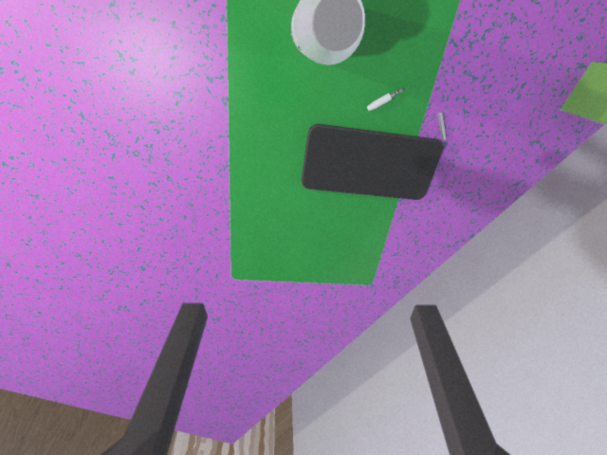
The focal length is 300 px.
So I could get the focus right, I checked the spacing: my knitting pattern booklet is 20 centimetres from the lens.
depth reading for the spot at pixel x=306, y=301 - 47.3 centimetres
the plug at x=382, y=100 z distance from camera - 31.5 centimetres
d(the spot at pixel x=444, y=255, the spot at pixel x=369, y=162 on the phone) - 19.7 centimetres
